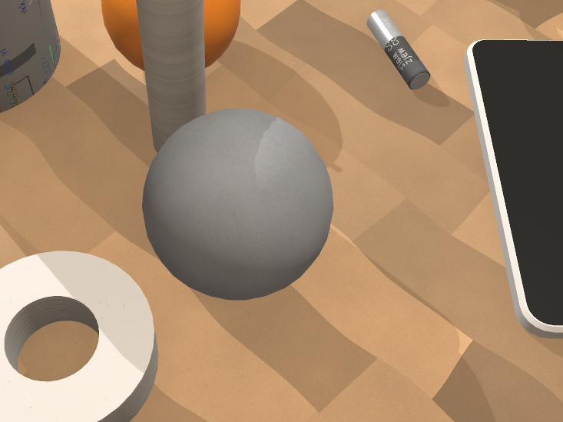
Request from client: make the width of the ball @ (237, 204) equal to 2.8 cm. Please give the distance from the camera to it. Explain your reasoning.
Real size ≈ 6.3 cm
Opposite edges: (142, 204), (332, 204)
Size in pixels = 332 − 142 = 190 px
Focal length ≈ 720 px
Depth = focal length × real size ÷ size in pixels = 720 × 6.3 ÷ 190 = 23.9 cm
